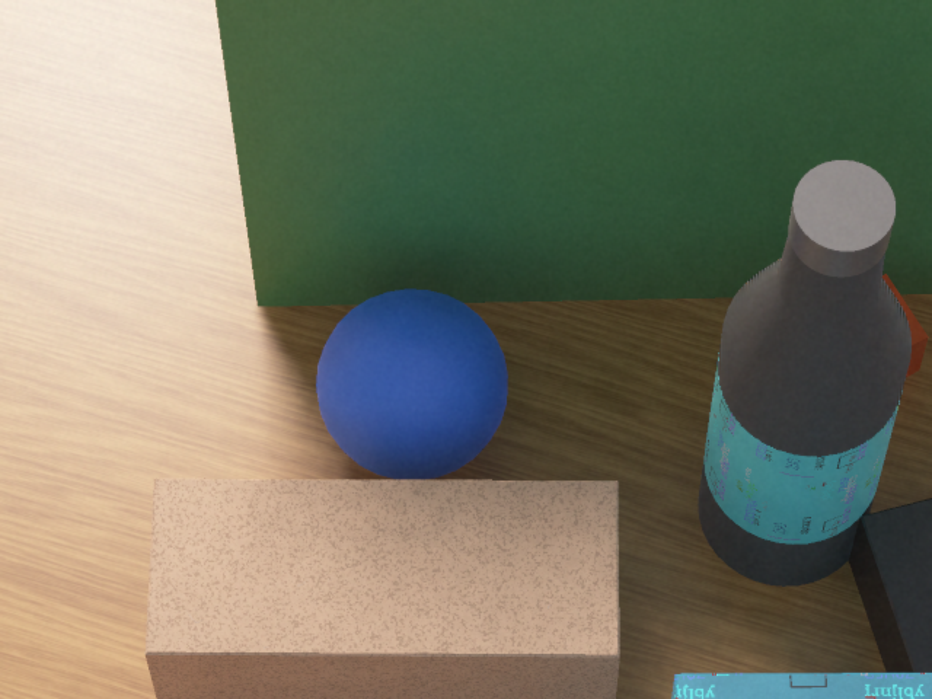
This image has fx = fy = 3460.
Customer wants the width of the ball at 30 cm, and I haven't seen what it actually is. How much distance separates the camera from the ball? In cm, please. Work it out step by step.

Physical span ≈ 6.5 cm
Endpoints: (316, 379), (505, 388)
Span in pixels = √((505 - 316)² + (388 - 379)²) = 189 px
Depth = focal length × physical span / span in pixels = 3460 × 6.5 / 189 = 119.0 cm
